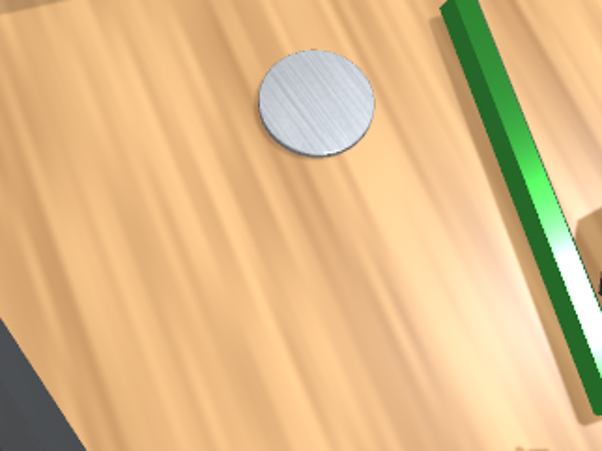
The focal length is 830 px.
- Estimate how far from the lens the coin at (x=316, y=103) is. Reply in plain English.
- The coin at (x=316, y=103) has a depth from the camera of 15.5 cm.
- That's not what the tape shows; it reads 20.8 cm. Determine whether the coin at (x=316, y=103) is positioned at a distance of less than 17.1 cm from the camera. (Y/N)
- N
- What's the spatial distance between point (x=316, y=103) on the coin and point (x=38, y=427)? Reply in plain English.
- Between point (x=316, y=103) on the coin and point (x=38, y=427), the distance is 10.2 cm.
